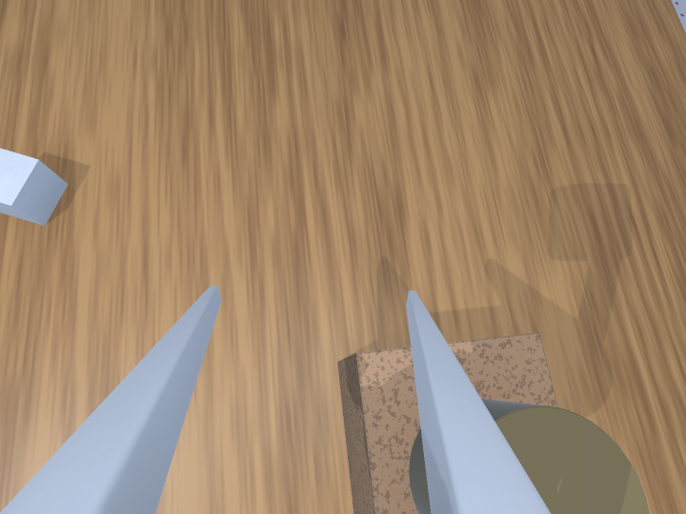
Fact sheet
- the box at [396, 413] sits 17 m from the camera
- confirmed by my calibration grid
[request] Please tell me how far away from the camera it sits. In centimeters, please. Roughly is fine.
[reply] 17 m can't be right. It looks like about 17 centimetres.
